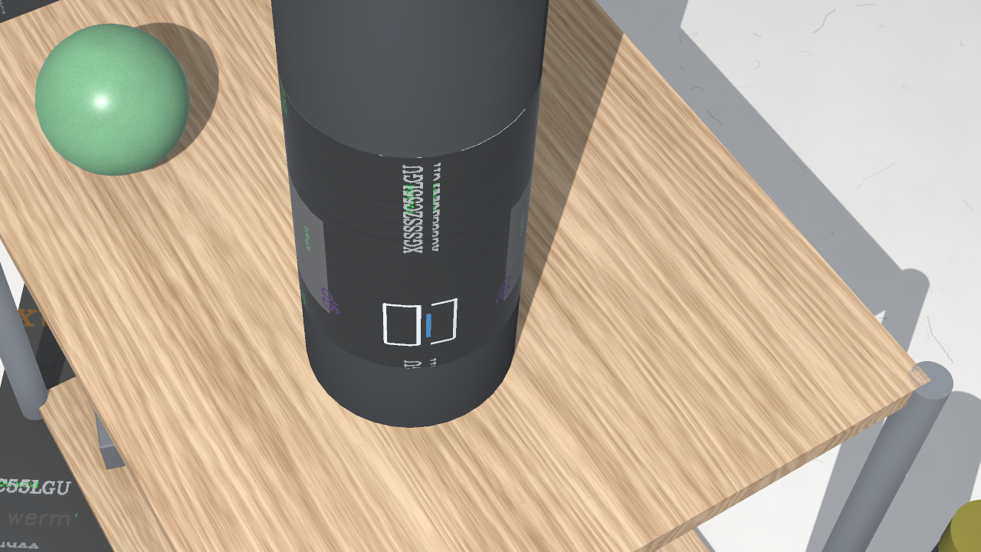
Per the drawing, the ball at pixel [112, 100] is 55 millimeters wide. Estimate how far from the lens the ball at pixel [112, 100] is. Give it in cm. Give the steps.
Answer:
Real size: about 5.5 cm (your figure)
Edges: (49, 142), (175, 57)
Size in the image = sqrt((175 - 49)^2 + (142 - 57)^2) = 152 px
Focal length: about 1620 px
Distance from the camera = focal length * real size / size in the image = 1620 * 5.5 / 152 = 58.6 cm
